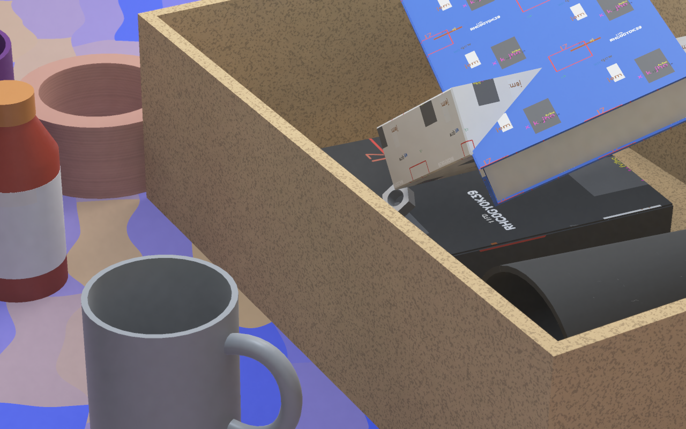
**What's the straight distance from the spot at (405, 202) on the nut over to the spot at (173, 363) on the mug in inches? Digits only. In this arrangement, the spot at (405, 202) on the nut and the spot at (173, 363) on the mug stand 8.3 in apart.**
8.3

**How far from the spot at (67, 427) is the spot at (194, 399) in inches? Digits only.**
3.3

